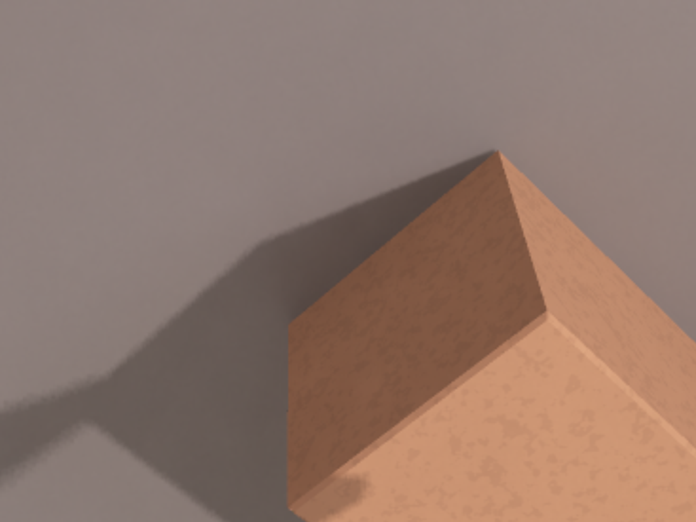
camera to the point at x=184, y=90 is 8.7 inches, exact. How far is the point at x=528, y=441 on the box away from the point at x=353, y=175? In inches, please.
2.4 inches
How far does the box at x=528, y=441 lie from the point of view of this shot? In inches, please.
7.7 inches
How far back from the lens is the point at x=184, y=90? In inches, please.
8.7 inches
